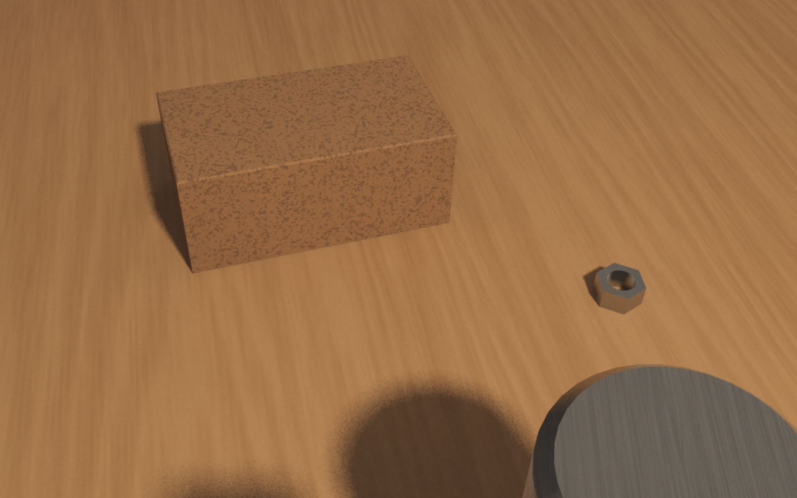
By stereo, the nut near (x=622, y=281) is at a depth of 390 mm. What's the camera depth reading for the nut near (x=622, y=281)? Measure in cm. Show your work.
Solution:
Depth = 39.0 cm (given)
So the depth is 39.0 cm.
